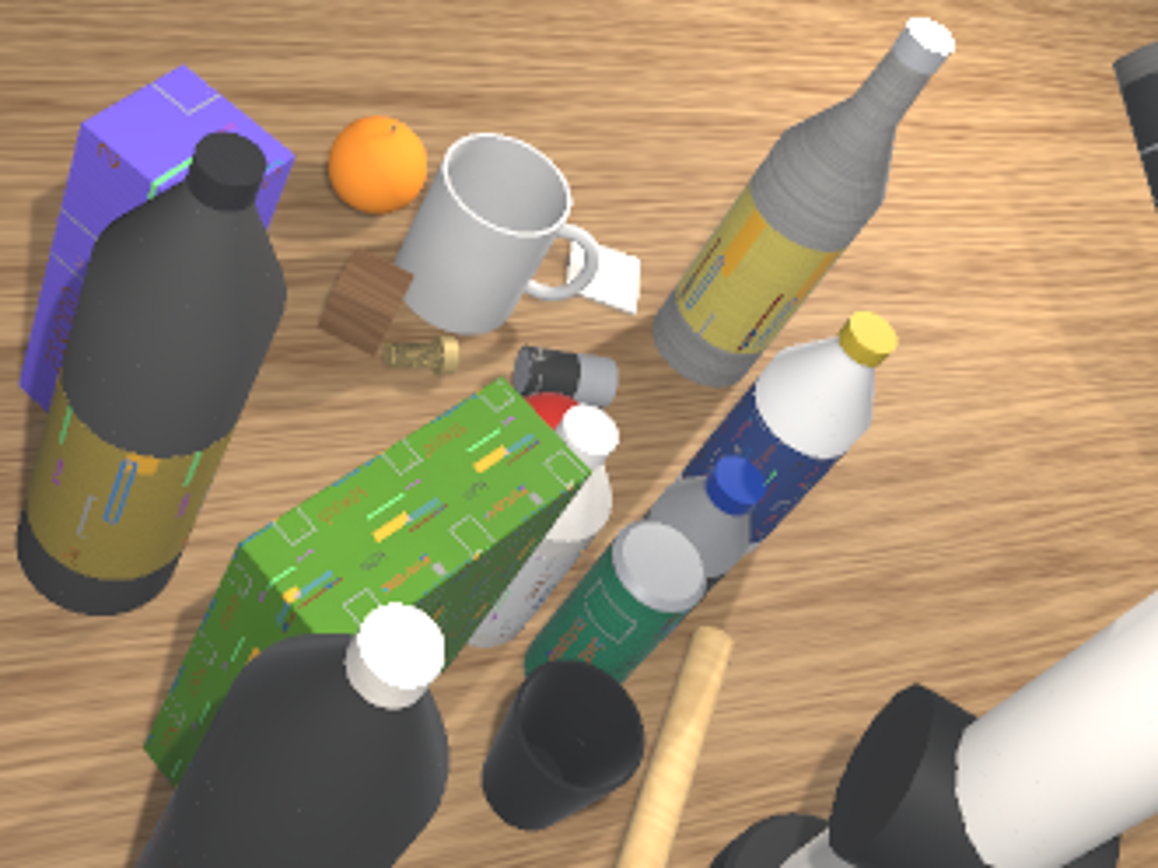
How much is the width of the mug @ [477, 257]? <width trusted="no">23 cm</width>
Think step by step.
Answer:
Distance from the camera ≈ 102.1 cm
Endpoints: (408, 268), (567, 193)
Apparent size = √((567 - 408)² + (268 - 193)²) = 176 px
Focal length ≈ 1560 px
Actual size = distance from the camera · apparent size / focal length = 102.1 · 176 / 1560 = 11.5 cm
